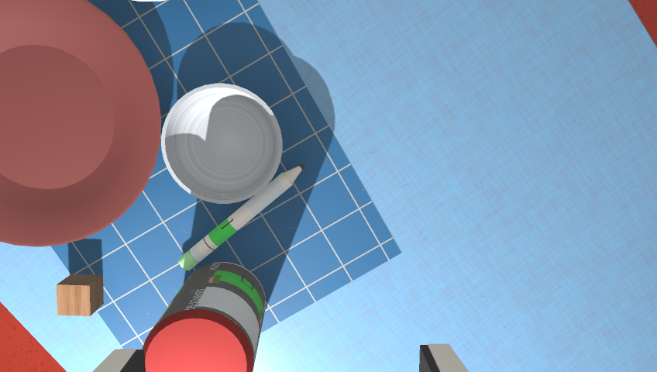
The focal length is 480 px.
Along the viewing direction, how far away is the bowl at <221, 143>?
39.8 cm.

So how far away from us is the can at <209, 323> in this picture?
31.1 cm.

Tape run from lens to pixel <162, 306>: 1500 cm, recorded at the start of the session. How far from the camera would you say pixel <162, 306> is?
That 1500 cm doesn't fit this picture. I'd estimate 42.1 cm.

